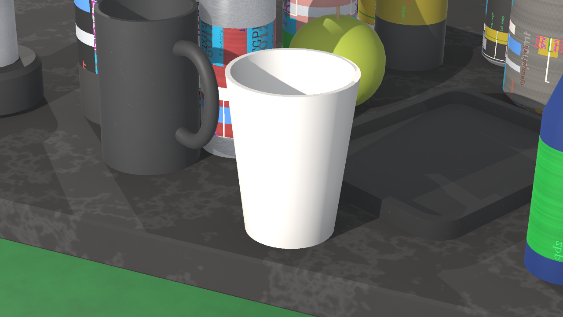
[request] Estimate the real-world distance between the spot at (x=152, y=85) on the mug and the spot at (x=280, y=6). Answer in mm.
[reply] 382 millimeters
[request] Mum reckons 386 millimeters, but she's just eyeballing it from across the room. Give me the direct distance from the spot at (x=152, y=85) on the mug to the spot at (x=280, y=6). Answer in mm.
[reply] 382 millimeters
